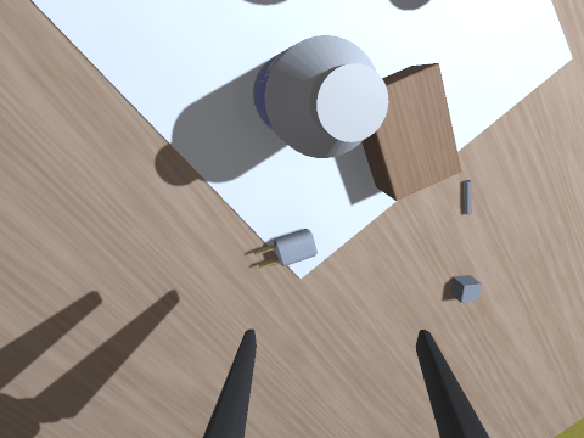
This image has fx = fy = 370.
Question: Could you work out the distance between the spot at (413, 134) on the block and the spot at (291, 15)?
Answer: About 12 centimetres.

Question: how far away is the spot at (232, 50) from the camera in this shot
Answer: About 25.9 centimetres.

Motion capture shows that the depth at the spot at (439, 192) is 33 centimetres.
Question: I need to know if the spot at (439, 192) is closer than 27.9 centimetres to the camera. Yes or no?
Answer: No.

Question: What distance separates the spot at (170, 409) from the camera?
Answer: About 36 centimetres.

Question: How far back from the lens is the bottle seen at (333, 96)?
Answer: About 14.4 centimetres.

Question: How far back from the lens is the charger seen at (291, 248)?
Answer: About 30 centimetres.

